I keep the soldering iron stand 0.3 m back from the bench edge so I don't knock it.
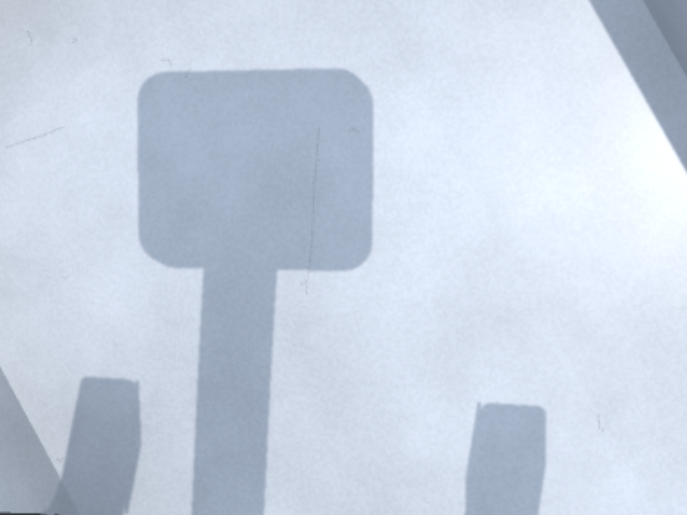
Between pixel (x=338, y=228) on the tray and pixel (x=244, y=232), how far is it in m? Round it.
~0.02 m.
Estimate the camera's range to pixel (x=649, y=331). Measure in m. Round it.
~0.18 m.
